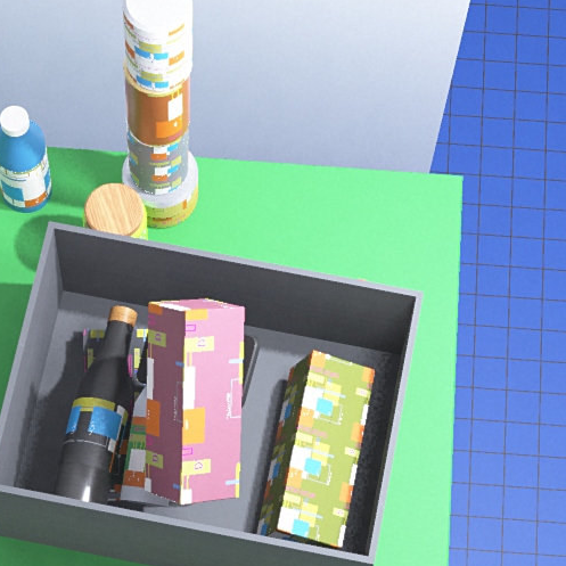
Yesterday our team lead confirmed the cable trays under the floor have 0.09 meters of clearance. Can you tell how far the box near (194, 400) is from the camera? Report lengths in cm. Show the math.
Physical size ≈ 20.2 cm
Endpoints: (192, 503), (196, 300)
Size in pixels = √((196 - 192)² + (503 - 300)²) = 203 px
Focal length ≈ 2080 px
Distance from the camera = focal length × physical size / size in pixels = 2080 × 20.2 / 203 = 207.0 cm
